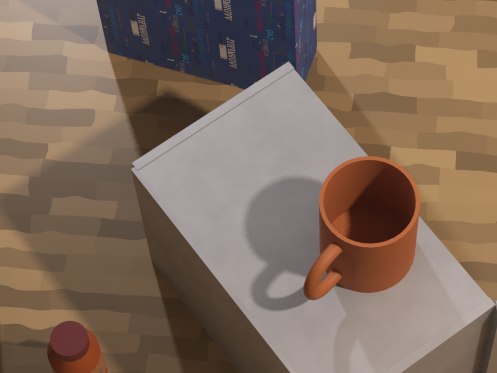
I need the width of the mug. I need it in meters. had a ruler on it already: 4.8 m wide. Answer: About 0.07 m, going by the photo. Is 4.8 m a typo?
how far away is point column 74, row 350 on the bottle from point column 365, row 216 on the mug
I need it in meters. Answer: 0.26 m
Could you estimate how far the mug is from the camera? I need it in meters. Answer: 1.37 m
